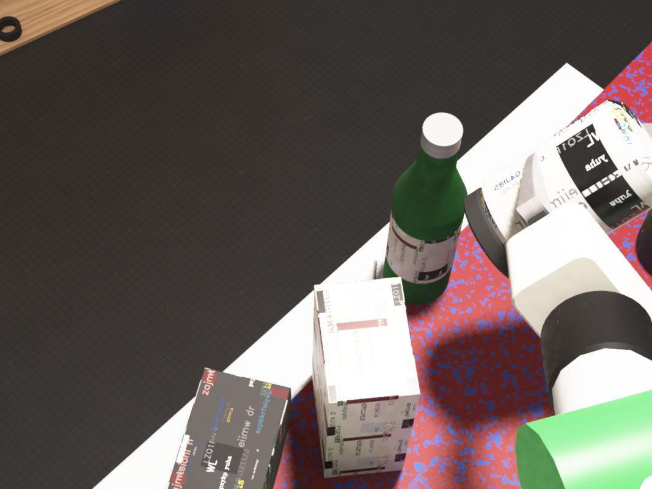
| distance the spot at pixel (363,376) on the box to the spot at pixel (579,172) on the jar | 20.9 centimeters |
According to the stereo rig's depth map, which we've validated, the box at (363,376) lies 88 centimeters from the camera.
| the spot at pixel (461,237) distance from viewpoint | 113.2 centimeters |
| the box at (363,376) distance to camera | 88 centimeters |
